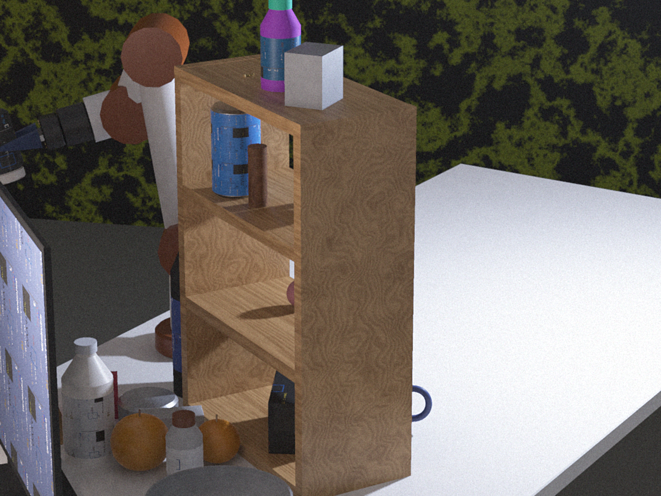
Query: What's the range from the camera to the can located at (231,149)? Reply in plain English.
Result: That's 2.62 m.
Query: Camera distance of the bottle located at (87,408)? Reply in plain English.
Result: Close to 2.62 m.
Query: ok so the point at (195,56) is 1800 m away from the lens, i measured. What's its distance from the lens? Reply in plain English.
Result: Roughly 6.07 m. The 1800 m figure must have the wrong number or unit.
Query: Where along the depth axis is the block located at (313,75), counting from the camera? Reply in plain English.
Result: Roughly 2.44 m from the viewpoint.
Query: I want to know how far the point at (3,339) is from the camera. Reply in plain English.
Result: Looks like 2.42 m.
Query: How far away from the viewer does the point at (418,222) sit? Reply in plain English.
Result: It's about 3.63 m away.
